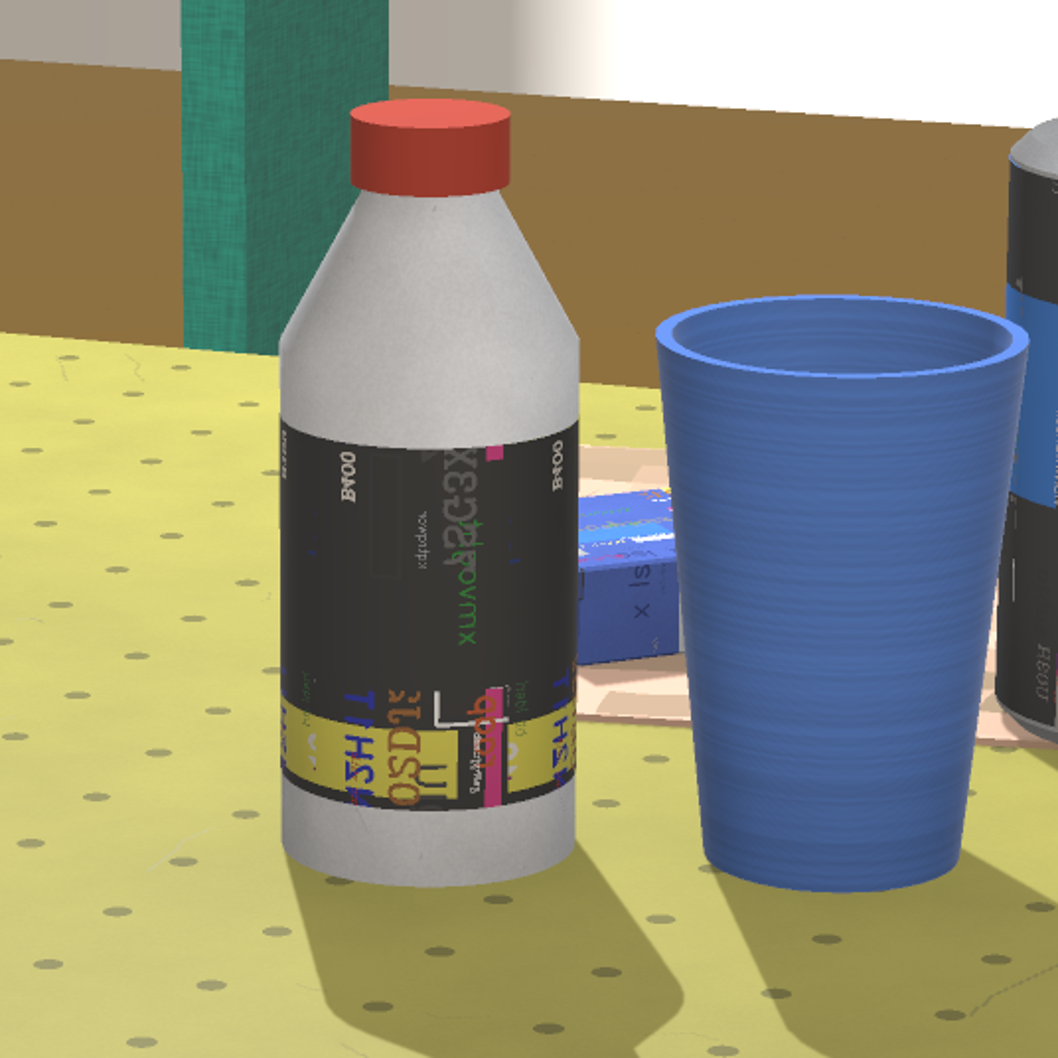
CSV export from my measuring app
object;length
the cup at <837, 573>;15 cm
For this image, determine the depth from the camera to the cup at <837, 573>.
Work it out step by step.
Physical span = 15.0 cm (as stated)
Edge pixels: (842, 297), (842, 891)
Span in pixels = 891 - 297 = 594 px
Focal length ~ 5720 px
Depth = focal length * physical span / span in pixels = 5720 * 15.0 / 594 = 144.4 cm
